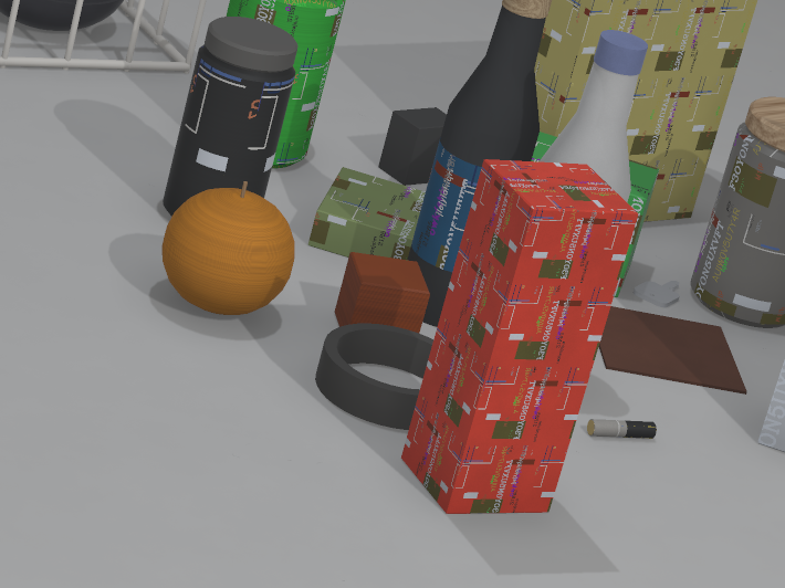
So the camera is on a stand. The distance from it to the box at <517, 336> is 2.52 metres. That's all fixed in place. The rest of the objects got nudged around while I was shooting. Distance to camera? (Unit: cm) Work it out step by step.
Depth = 252.0 cm (from the question)
No estimate is needed, so the answer is 252.0 cm.
